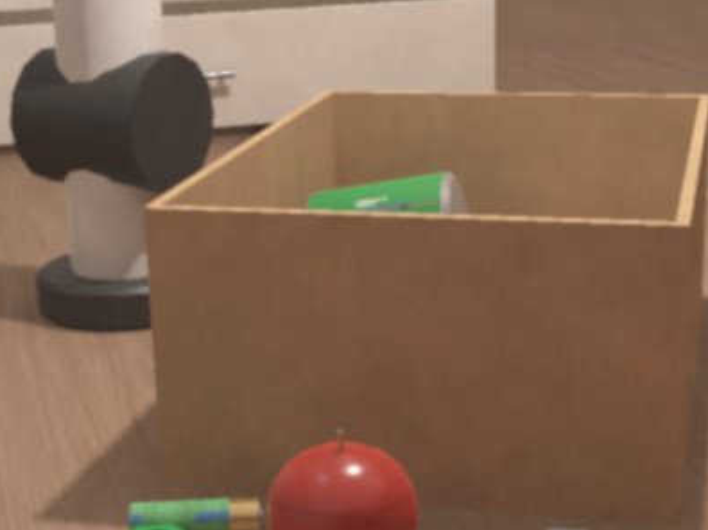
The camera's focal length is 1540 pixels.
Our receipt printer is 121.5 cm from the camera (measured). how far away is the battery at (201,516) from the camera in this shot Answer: 83.2 cm
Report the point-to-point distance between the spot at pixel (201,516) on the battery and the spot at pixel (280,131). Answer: 35.3 cm
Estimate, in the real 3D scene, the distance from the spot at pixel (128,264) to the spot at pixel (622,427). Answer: 50.7 cm
